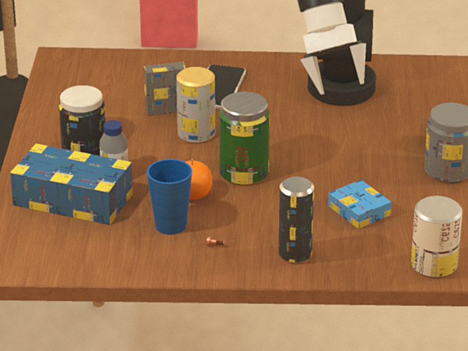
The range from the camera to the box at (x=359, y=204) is 258 centimeters.
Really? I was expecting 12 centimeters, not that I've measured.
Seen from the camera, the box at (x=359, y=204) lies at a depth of 258 centimeters.
